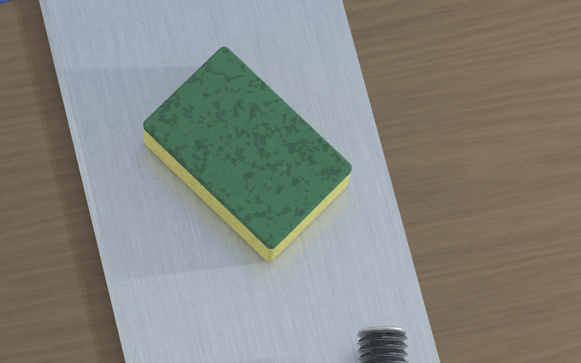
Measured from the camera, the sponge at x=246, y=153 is 4 ft away.
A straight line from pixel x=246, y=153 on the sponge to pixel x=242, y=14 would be 0.3 ft long.
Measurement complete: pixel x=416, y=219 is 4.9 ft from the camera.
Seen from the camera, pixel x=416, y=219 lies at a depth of 4.9 ft.
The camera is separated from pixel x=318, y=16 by 4.1 ft.
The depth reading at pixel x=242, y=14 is 4.1 ft.
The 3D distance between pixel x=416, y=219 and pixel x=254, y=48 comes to 0.9 ft.
